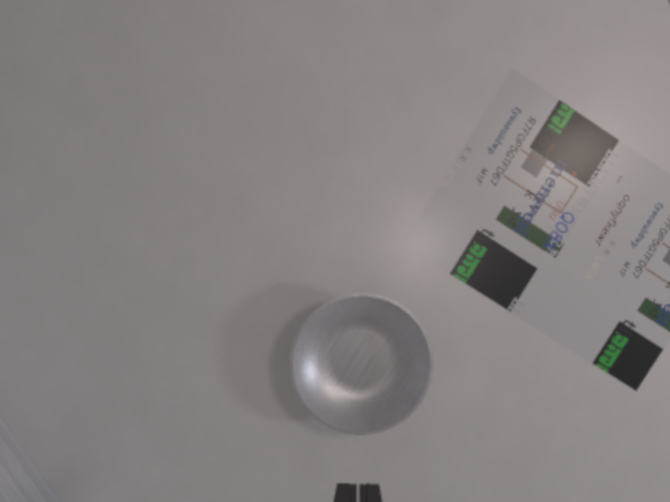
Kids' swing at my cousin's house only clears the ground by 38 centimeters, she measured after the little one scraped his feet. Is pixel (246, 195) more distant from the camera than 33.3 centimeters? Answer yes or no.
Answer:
Yes
